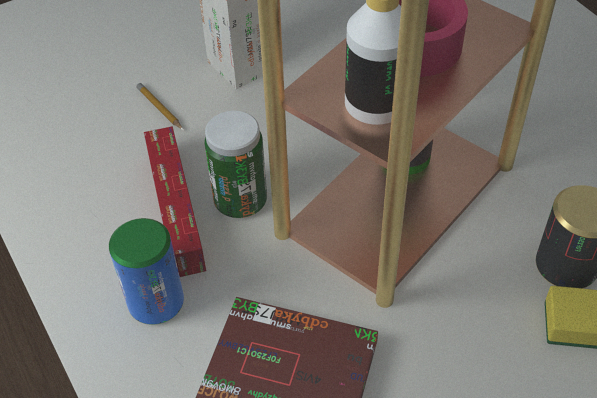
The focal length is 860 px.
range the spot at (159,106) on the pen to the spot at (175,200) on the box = 211 millimetres
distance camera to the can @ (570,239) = 935 millimetres
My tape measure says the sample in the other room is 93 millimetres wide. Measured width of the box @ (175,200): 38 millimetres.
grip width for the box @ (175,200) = 38 millimetres
